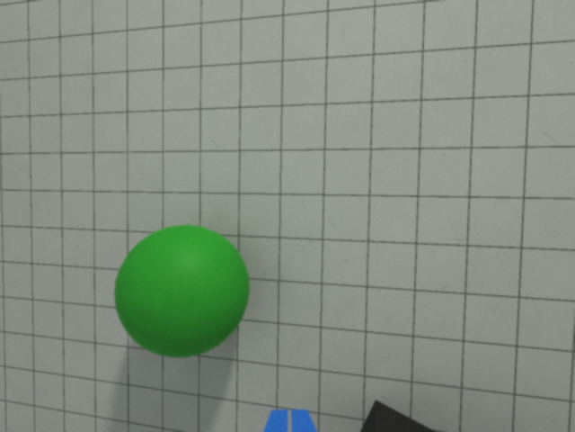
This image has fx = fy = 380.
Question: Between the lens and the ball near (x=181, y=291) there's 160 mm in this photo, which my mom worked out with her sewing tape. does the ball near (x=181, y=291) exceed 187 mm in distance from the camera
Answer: no

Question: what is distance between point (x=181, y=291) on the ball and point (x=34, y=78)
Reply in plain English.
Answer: I get 192 mm.

